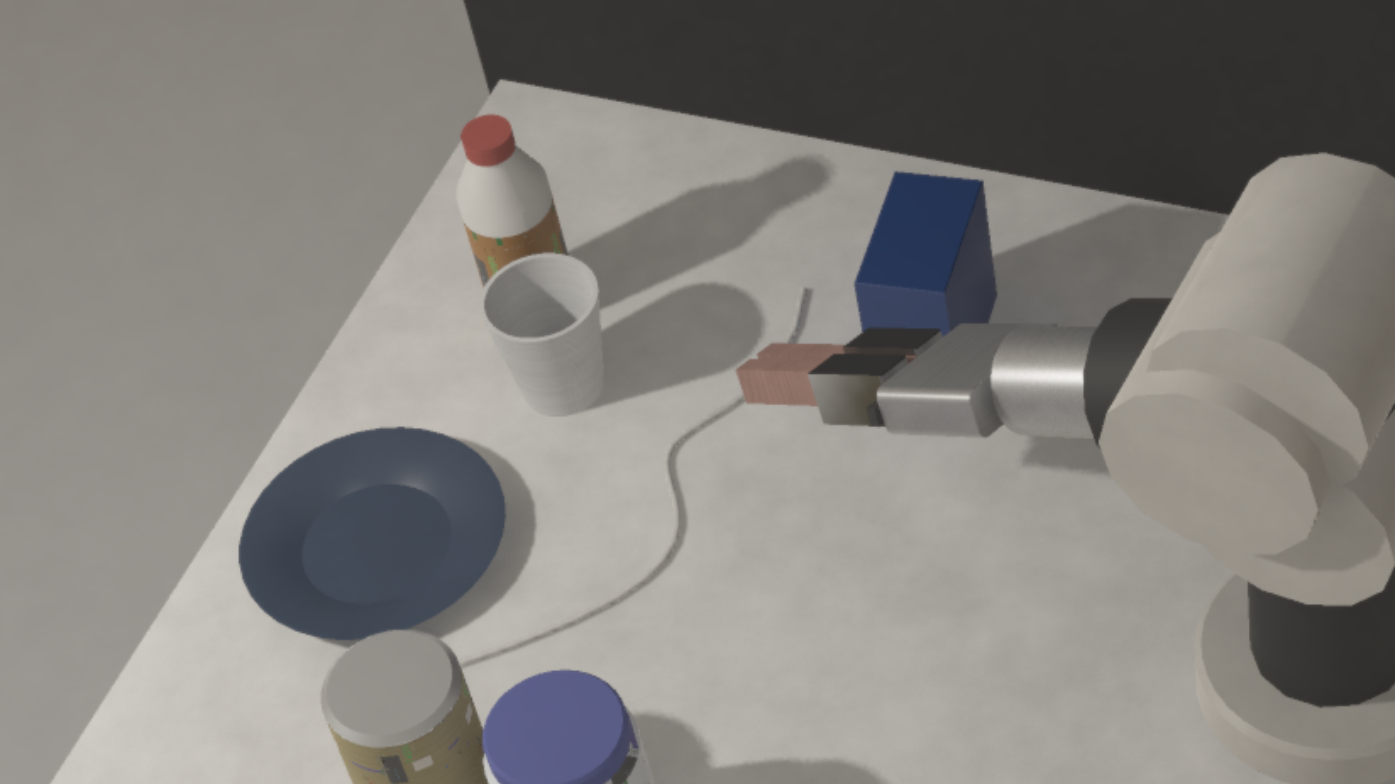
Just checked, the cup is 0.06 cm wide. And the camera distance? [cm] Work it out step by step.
0.06 cm can't be right, so I'll go by the picture.
Physical span ≈ 6.2 cm
Edges: (493, 338), (600, 332)
Span in pixels = √((600 - 493)² + (338 - 332)²) = 107 px
Focal length ≈ 3110 px
Depth = focal length × physical span / span in pixels = 3110 × 6.2 / 107 = 180.2 cm
